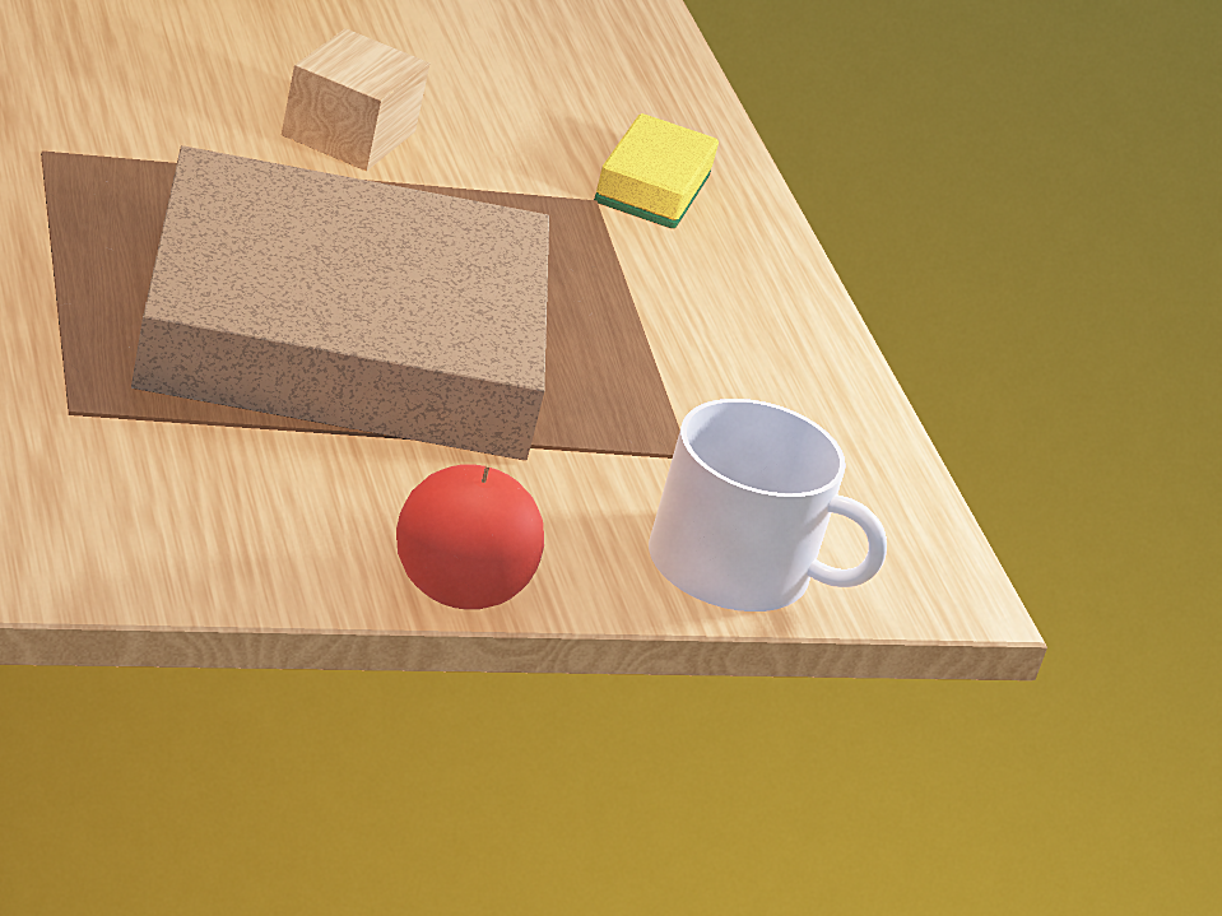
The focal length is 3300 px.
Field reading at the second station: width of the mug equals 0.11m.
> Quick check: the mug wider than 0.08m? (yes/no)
yes
